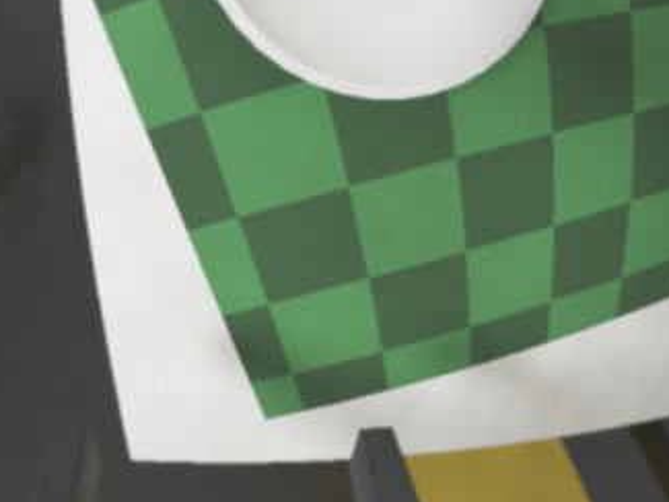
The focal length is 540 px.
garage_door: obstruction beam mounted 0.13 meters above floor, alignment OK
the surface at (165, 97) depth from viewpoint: 0.14 meters.
